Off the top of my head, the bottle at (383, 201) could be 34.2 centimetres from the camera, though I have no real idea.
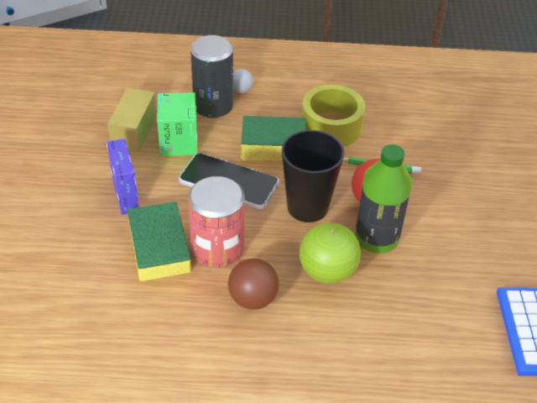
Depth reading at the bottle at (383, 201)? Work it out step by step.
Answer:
Real size ≈ 6.2 cm
Opposite edges: (361, 194), (407, 203)
Size in pixels = √((407 - 361)² + (203 - 194)²) = 47 px
Focal length ≈ 820 px
Distance from the camera = focal length · real size / size in pixels = 820 · 6.2 / 47 = 108.2 cm
